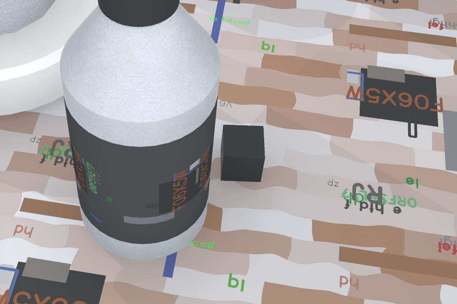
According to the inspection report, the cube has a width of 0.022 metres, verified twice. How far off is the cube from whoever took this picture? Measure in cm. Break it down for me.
Real span = 2.2 cm (given)
Opposite edges: (221, 152), (265, 154)
Span in pixels = √((265 - 221)² + (154 - 152)²) = 44 px
Focal length ≈ 770 px
Distance = focal length × real span / span in pixels = 770 × 2.2 / 44 = 38.5 cm
